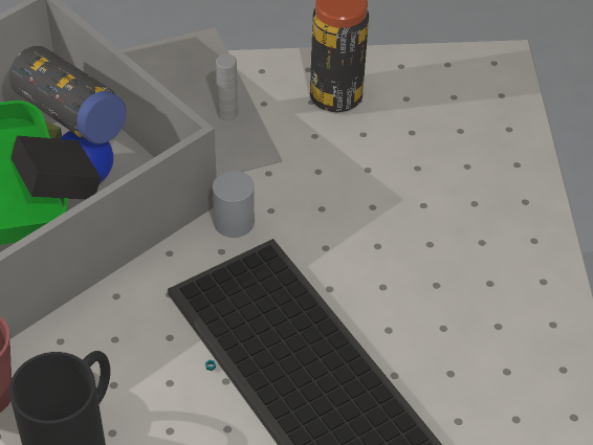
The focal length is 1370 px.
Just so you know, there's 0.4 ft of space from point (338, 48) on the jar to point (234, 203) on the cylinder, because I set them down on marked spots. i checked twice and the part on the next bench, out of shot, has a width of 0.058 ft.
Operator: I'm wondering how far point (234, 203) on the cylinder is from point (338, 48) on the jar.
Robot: 0.4 ft
